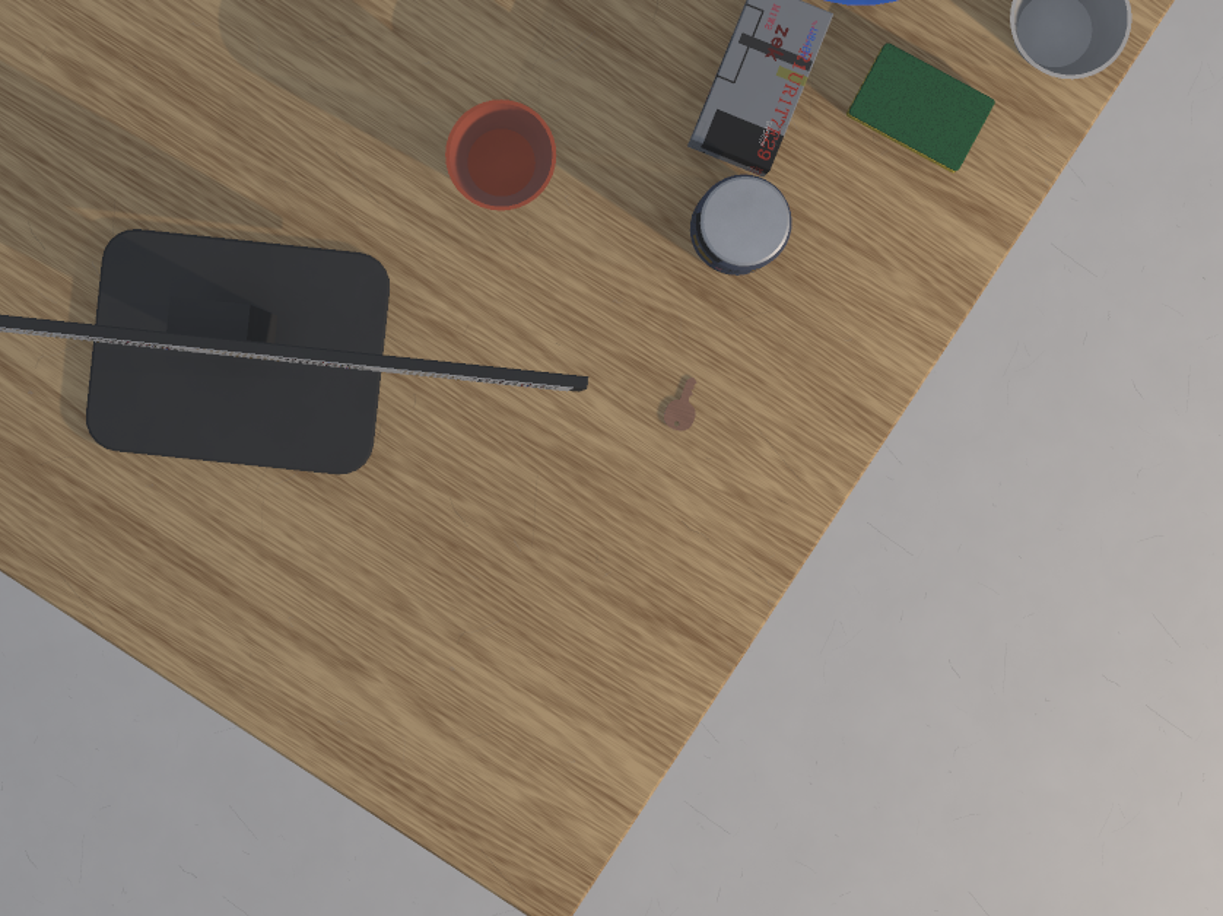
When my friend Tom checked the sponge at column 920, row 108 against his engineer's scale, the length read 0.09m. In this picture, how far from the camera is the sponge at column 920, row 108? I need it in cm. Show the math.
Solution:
Actual size = 9.0 cm (from the question)
Endpoints: (866, 78), (975, 137)
Size in pixels = √((975 - 866)² + (137 - 78)²) = 124 px
Focal length ≈ 3530 px
Depth = focal length × actual size / size in pixels = 3530 × 9.0 / 124 = 256.2 cm
